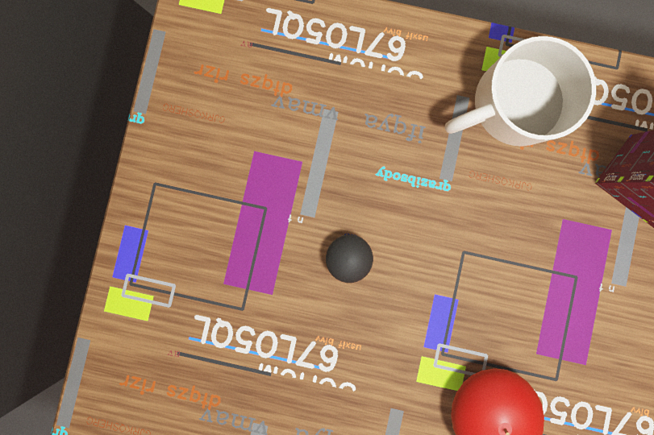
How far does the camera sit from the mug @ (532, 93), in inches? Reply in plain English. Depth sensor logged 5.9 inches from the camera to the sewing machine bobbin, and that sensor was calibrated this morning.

26.1 inches from the camera.

